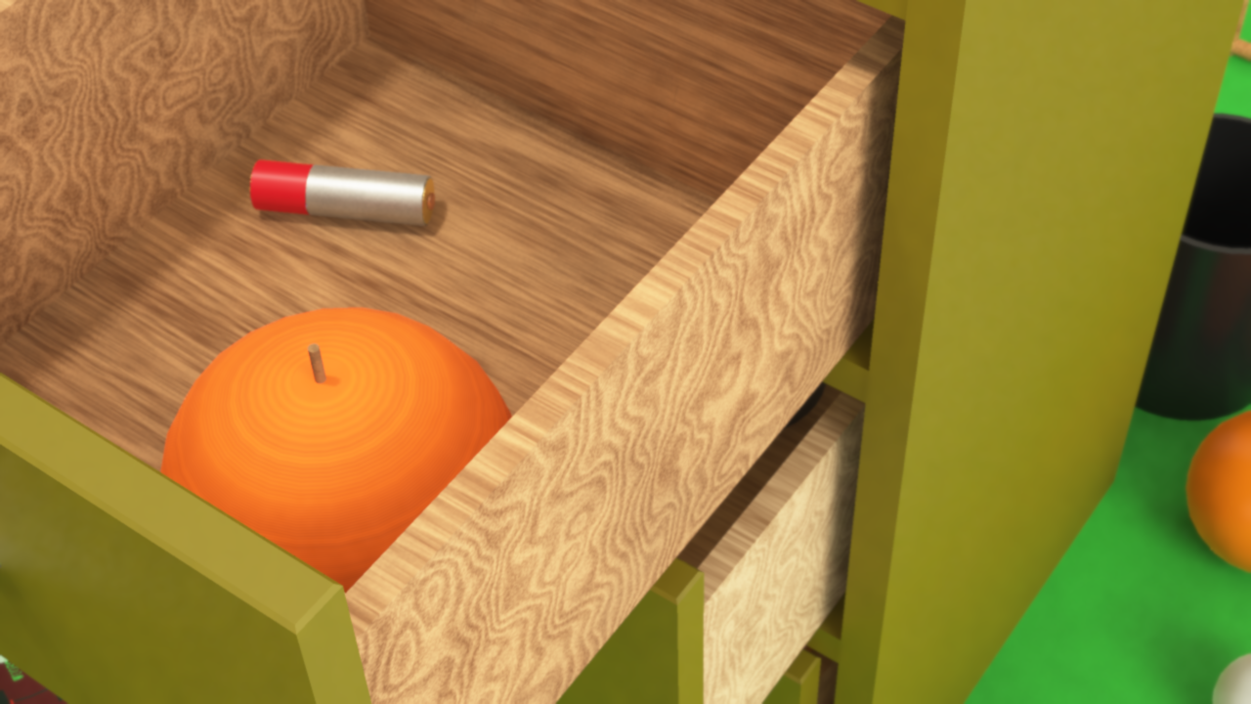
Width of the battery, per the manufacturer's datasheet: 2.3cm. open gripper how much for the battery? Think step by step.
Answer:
True size ≈ 2.3 cm (given)
Answer: 2.3 cm
